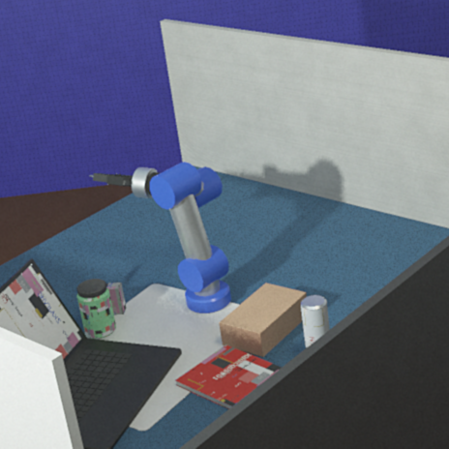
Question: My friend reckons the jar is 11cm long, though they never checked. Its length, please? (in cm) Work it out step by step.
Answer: Distance ≈ 247.4 cm
Opposite edges: (90, 280), (102, 337)
Size in the image = √((102 − 90)² + (337 − 280)²) = 58 px
Focal length ≈ 1120 px
Actual size = distance × size in the image / focal length = 247.4 × 58 / 1120 = 12.8 cm
